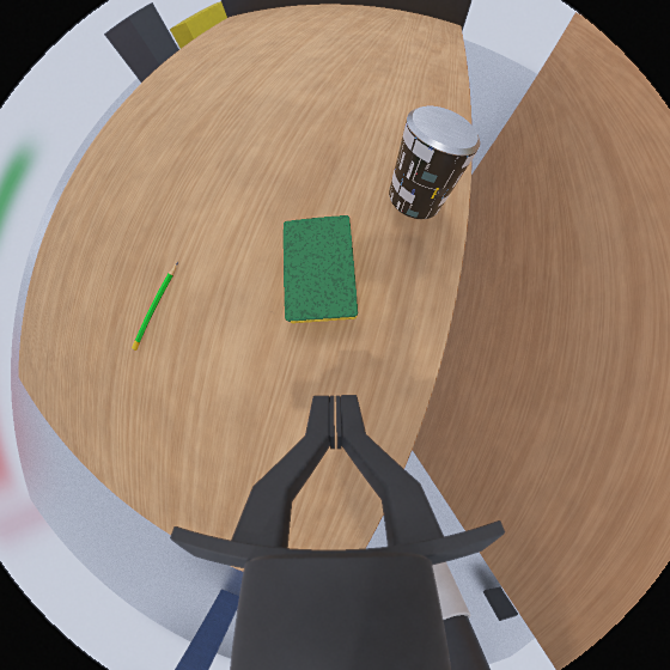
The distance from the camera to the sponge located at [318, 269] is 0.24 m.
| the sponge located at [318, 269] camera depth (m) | 0.24 |
